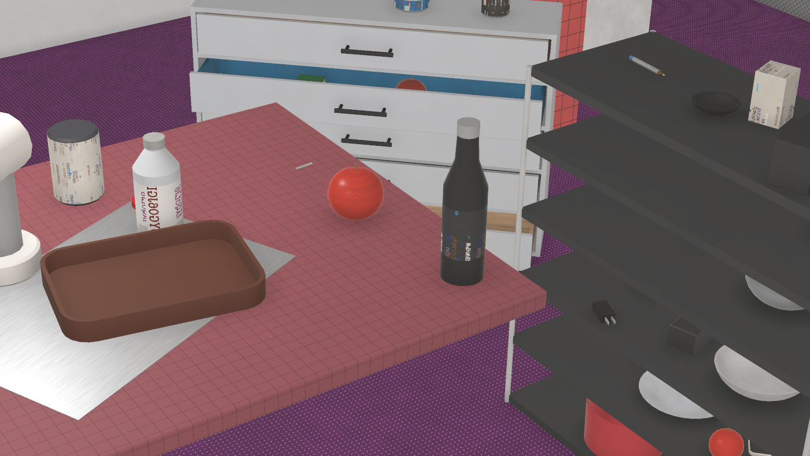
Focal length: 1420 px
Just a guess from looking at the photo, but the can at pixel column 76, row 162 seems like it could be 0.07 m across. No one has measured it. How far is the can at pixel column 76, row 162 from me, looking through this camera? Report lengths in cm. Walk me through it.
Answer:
True size ≈ 7.3 cm
Edges: (50, 165), (101, 160)
Size in the image = sqrt((101 - 50)^2 + (165 - 160)^2) = 51 px
Distance from the camera = focal length * true size / size in the image = 1420 * 7.3 / 51 = 203.3 cm
